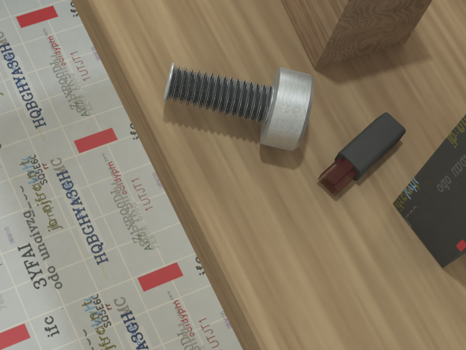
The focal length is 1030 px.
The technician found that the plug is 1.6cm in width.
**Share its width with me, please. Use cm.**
1.6

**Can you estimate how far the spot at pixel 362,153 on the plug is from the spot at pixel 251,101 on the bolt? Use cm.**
6.1

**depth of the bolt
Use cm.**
49.1

